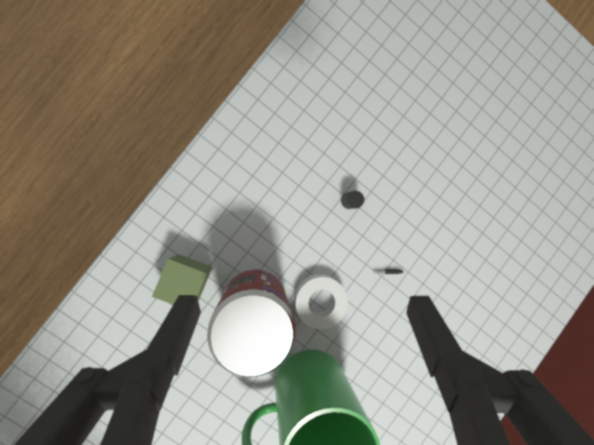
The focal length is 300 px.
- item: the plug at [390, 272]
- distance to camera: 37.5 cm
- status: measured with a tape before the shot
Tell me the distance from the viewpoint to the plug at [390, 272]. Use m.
0.375 m
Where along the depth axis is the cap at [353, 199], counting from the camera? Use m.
Roughly 0.347 m
